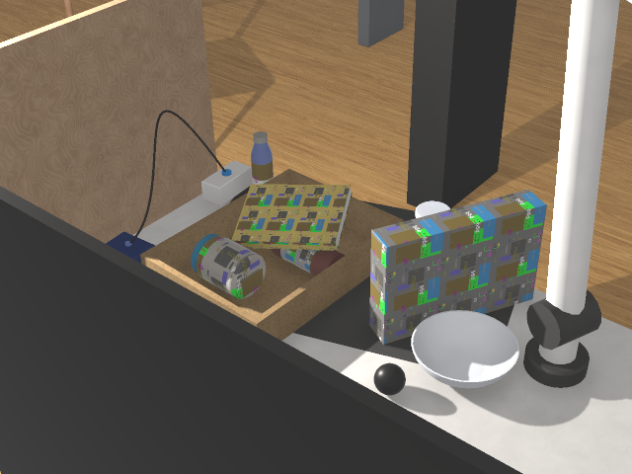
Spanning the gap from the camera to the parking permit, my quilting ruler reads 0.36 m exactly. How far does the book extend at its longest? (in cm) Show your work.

Distance ~ 169.4 cm
Opposite edges: (239, 217), (346, 217)
Span in the image = 346 - 239 = 107 px
Focal length ~ 900 px
True span = distance * span in the image / focal length = 169.4 * 107 / 900 = 20.1 cm
